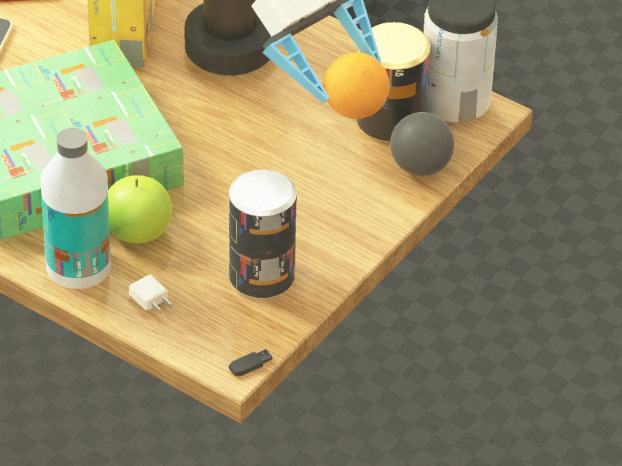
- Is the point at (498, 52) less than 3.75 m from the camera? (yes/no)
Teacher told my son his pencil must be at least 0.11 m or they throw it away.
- no
